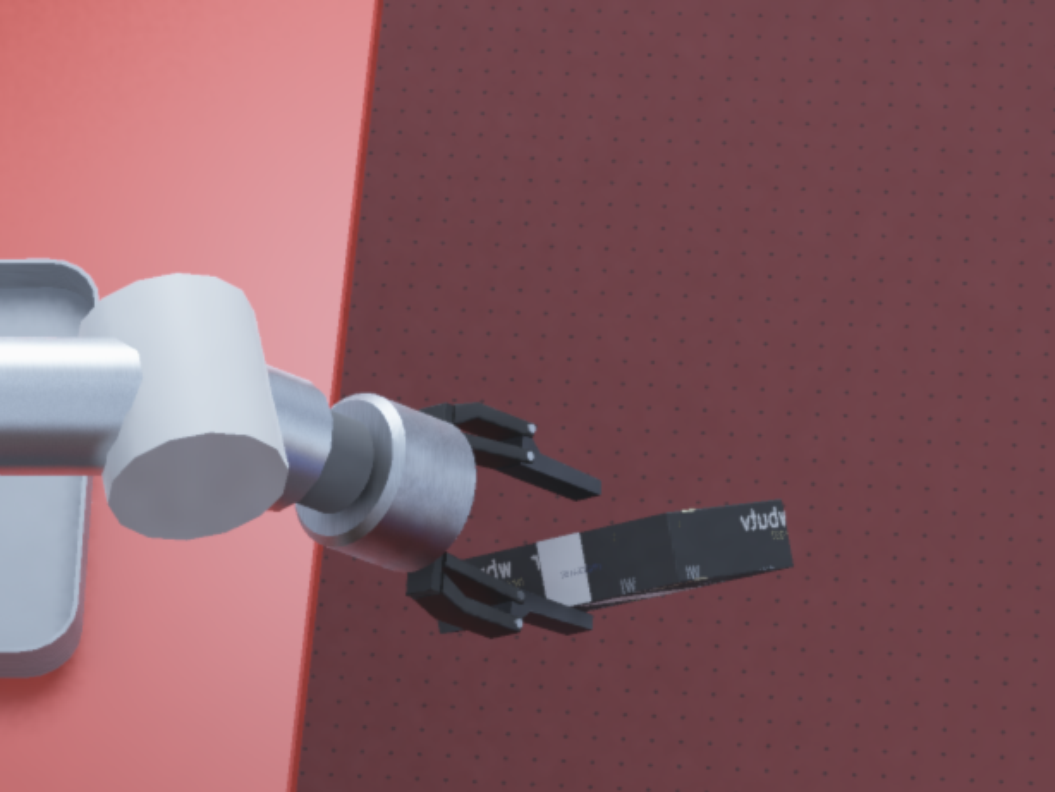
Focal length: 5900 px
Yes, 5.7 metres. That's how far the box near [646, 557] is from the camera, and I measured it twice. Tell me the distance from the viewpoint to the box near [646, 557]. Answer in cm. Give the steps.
Distance ≈ 570.0 cm (from the question)
Answer: 570.0 cm
